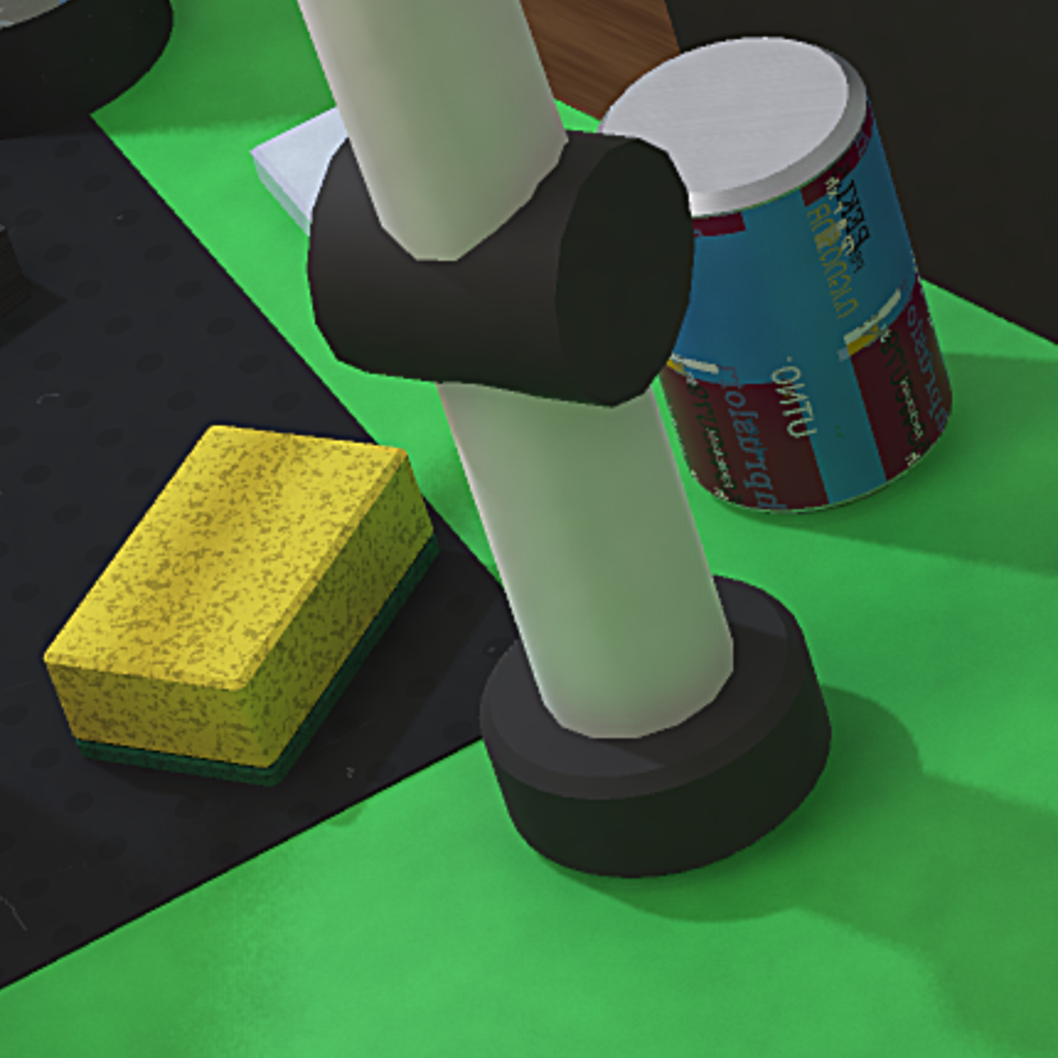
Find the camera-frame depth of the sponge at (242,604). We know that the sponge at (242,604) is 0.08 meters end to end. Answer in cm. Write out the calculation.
Real size ≈ 8.0 cm (given)
Opposite edges: (129, 764), (358, 444)
Size in pixels = √((358 - 129)² + (764 - 444)²) = 393 px
Focal length ≈ 7260 px
Depth = focal length × real size / size in pixels = 7260 × 8.0 / 393 = 147.8 cm
